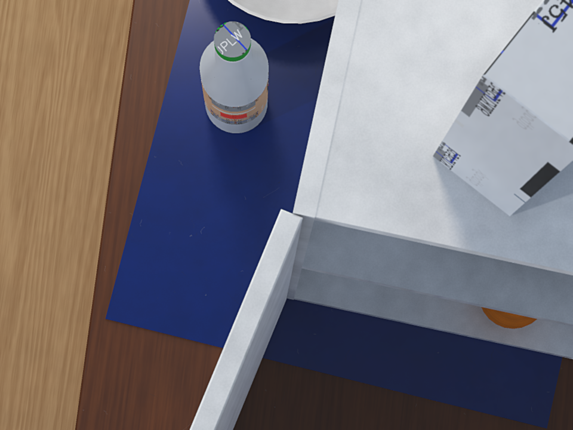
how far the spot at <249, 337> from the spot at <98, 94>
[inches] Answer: Looks like 50.8 in.
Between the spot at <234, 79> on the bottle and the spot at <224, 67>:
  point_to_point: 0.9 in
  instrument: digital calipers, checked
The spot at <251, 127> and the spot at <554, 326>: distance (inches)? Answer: 12.5 in
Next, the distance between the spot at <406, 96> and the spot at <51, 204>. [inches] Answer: Straight line: 46.3 in.
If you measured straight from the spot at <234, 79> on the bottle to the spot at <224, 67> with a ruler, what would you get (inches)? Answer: Straight line: 0.9 in.
